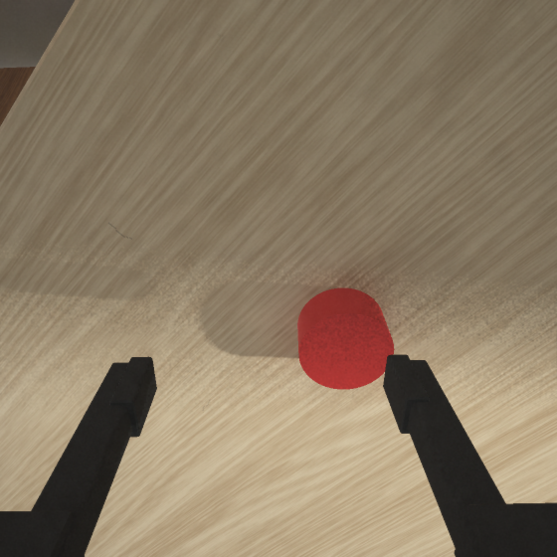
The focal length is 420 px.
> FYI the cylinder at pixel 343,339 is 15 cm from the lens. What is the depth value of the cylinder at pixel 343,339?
15 cm.
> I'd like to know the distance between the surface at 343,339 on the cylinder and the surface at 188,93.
9.6 cm.
